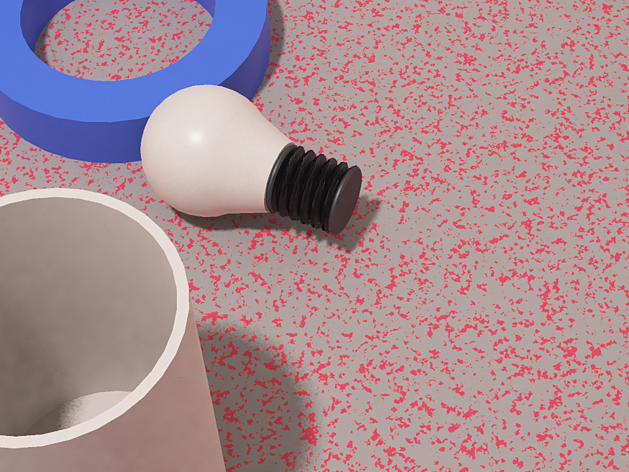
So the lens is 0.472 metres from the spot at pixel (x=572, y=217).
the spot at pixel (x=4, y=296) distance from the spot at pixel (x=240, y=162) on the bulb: 0.104 metres
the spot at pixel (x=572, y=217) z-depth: 0.472 metres
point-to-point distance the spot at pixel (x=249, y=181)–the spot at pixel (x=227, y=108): 0.027 metres
